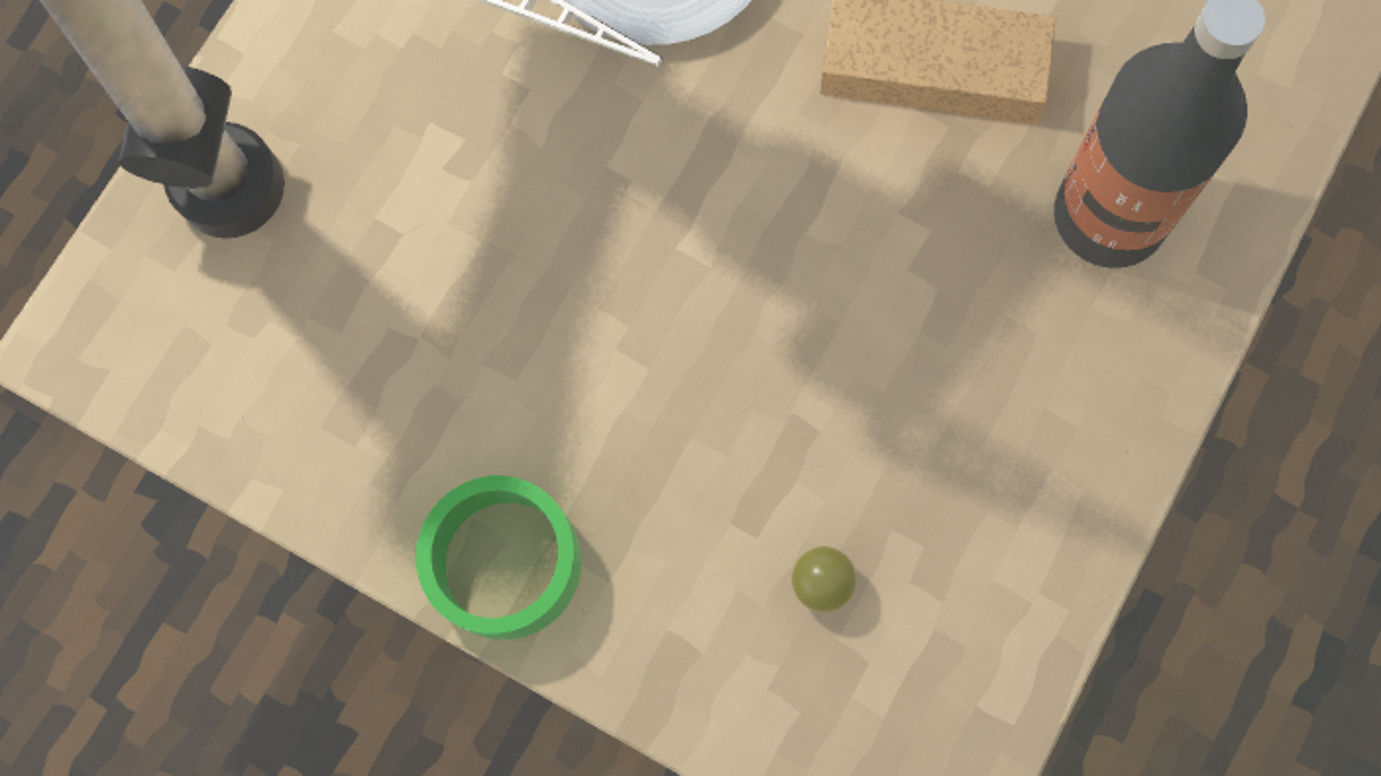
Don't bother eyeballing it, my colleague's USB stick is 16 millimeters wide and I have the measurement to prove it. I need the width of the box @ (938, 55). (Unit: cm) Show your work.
Distance ≈ 112.0 cm
Edge pixels: (931, 108), (945, 3)
Apparent span = √((945 - 931)² + (108 - 3)²) = 106 px
Focal length ≈ 1710 px
Physical span = distance · apparent span / focal length = 112.0 · 106 / 1710 = 6.9 cm
